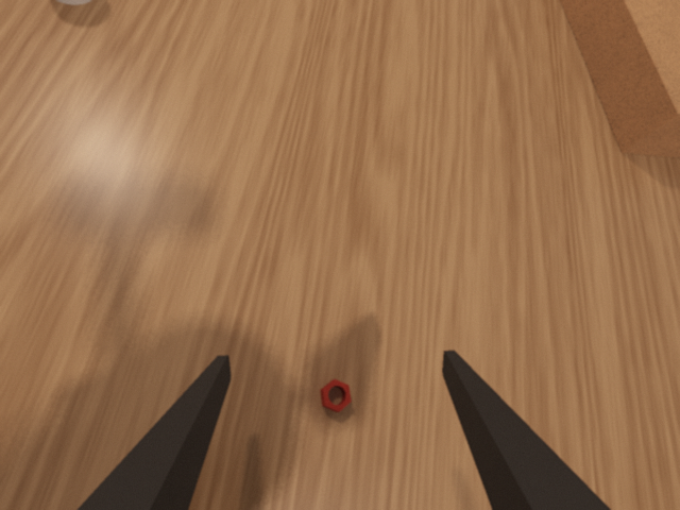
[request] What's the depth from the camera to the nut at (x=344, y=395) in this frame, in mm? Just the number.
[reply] 197
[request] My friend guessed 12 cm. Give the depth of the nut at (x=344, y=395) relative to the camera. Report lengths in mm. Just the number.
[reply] 197
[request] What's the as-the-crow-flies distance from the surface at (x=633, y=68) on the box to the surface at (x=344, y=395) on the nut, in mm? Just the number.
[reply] 326
